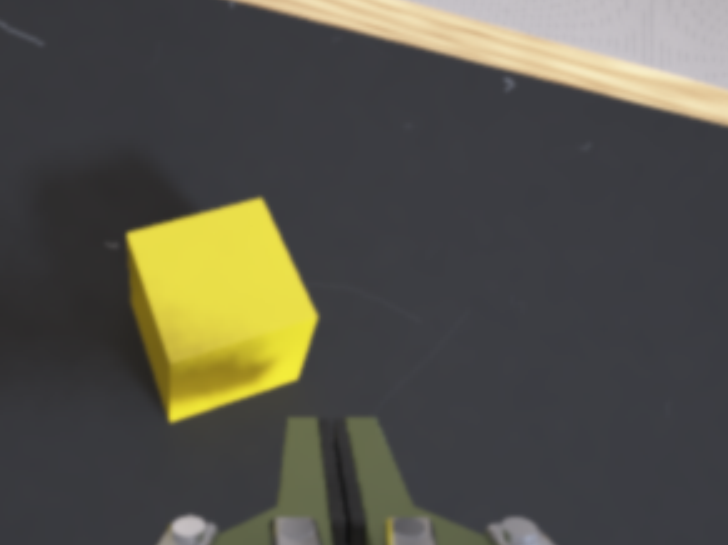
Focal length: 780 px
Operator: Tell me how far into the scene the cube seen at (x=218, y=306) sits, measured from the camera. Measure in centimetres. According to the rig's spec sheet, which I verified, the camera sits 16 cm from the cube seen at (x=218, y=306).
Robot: 16 cm
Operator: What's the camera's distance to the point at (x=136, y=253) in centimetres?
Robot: around 16.2 cm
